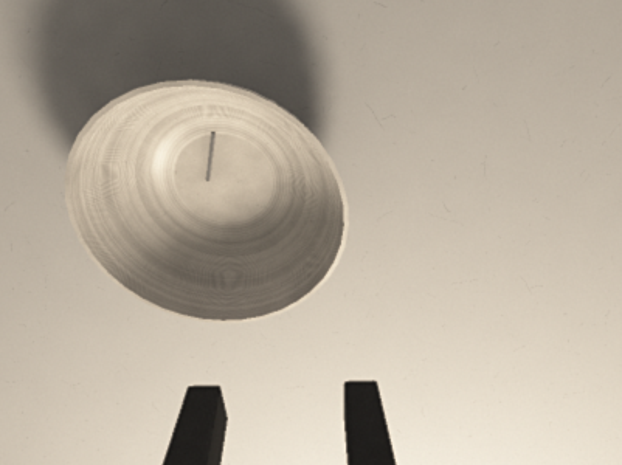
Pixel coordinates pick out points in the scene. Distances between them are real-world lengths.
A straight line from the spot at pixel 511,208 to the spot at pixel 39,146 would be 350 millimeters long.
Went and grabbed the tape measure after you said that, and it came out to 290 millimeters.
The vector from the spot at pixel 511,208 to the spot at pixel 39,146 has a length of 290 millimeters.
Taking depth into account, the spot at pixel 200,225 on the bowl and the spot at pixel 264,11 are 133 millimeters apart.
